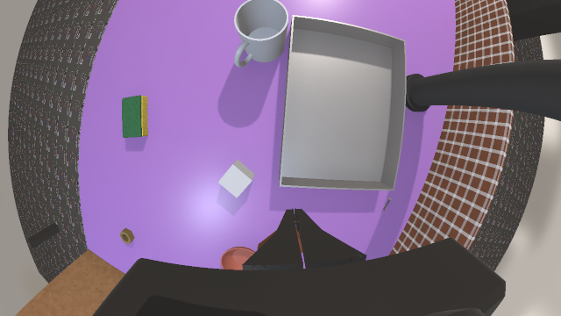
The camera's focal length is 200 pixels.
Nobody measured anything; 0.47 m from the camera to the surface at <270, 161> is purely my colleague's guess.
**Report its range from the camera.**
0.403 m.

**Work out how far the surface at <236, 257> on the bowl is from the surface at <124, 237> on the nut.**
0.338 m.

